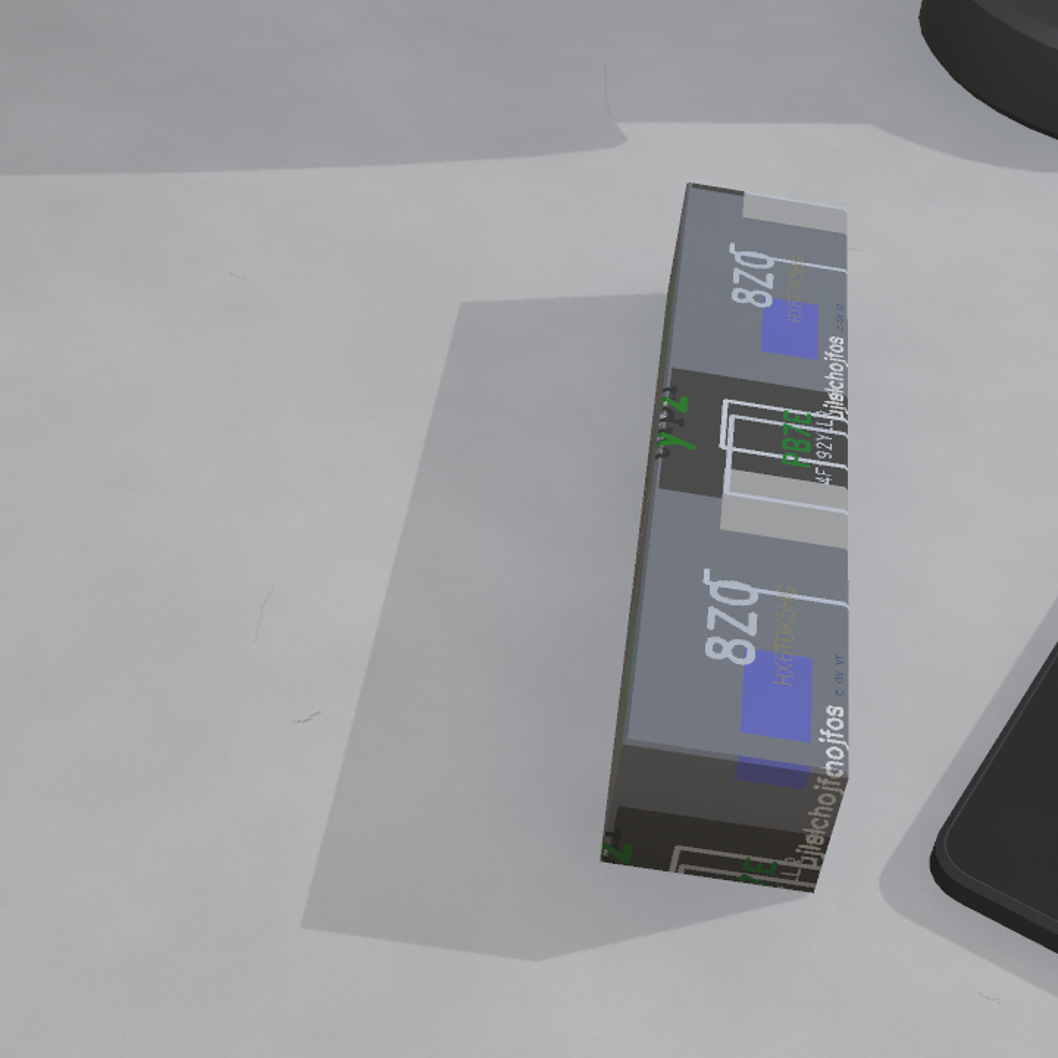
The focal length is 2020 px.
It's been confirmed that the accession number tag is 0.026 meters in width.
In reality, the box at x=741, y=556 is 0.044 meters wide.
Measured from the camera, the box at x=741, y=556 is 0.42 meters away.
